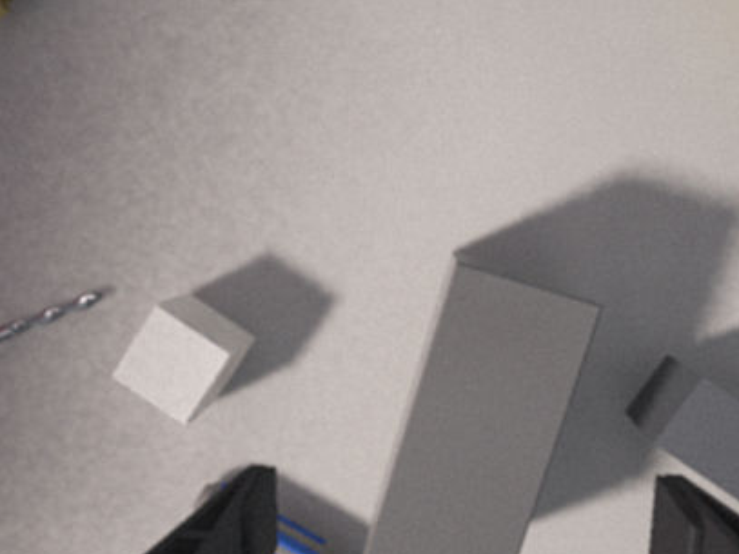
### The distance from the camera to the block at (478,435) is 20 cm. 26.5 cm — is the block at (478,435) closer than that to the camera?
Yes

